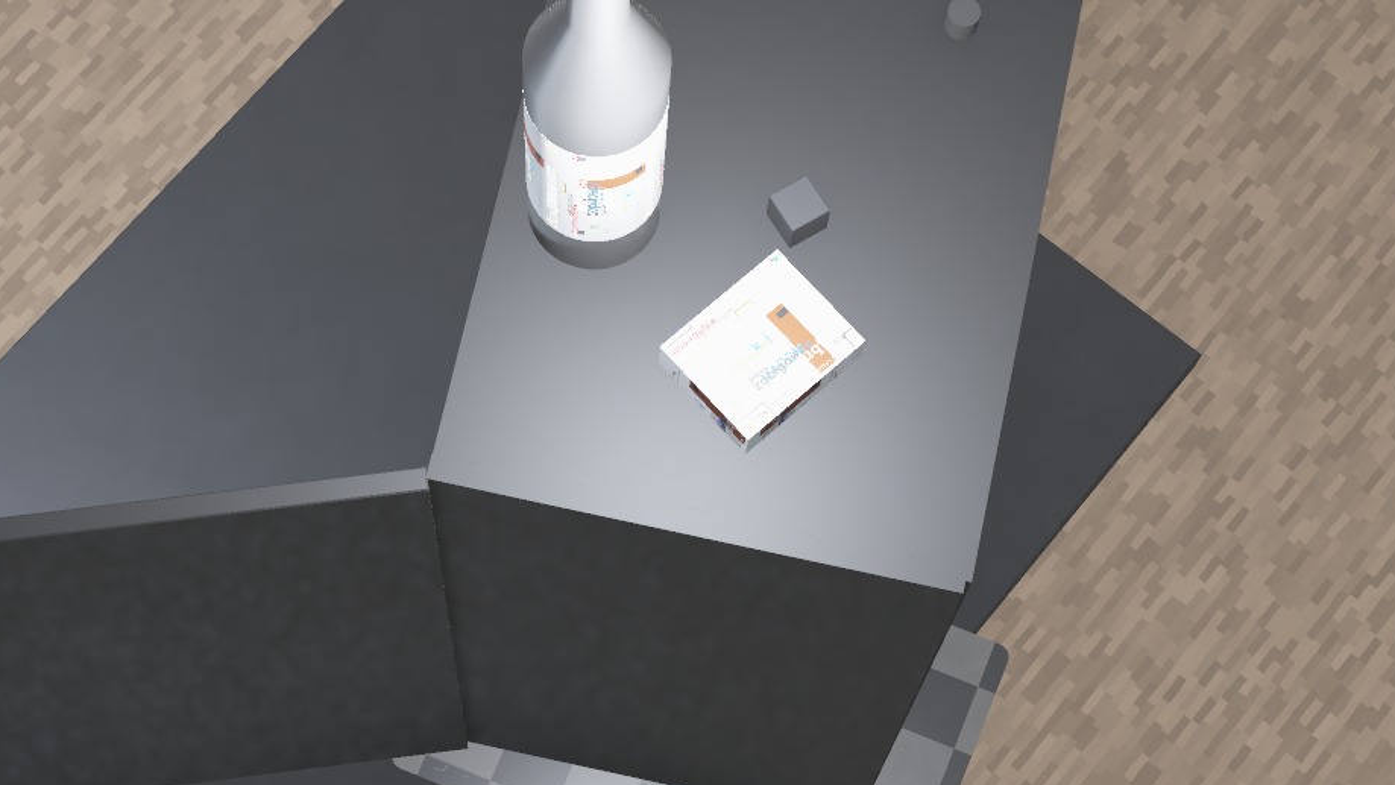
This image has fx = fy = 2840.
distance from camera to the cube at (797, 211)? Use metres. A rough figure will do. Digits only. 1.6
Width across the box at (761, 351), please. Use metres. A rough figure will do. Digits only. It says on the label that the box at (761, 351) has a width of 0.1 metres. 0.1
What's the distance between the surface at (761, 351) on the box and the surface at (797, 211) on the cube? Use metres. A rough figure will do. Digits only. 0.1
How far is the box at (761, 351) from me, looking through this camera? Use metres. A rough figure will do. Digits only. 1.7
